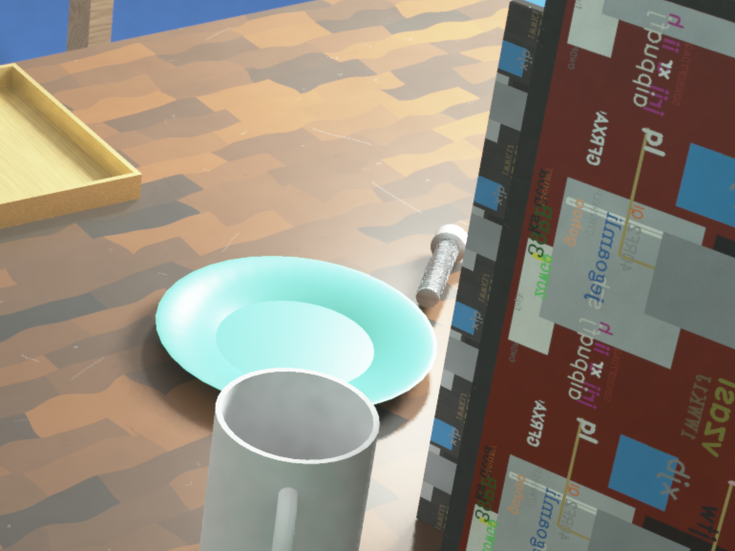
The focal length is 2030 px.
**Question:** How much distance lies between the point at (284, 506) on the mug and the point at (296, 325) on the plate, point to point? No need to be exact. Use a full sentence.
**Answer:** The Euclidean distance from the point at (284, 506) on the mug to the point at (296, 325) on the plate measures 32 cm.

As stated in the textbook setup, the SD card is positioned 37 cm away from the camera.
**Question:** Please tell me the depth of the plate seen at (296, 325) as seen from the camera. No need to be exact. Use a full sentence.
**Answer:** Relative to the camera, the plate seen at (296, 325) sits at a depth of 130 cm.

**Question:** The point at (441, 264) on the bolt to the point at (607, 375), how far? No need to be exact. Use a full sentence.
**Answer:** Between the point at (441, 264) on the bolt and the point at (607, 375), the distance is 51 cm.

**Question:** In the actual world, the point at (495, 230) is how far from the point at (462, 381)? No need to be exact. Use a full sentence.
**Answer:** In the real scene, the point at (495, 230) and the point at (462, 381) are separated by 9 cm, point to point.

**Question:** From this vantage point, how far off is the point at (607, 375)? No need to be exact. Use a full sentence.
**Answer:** The distance from the camera to the point at (607, 375) is 85 cm.

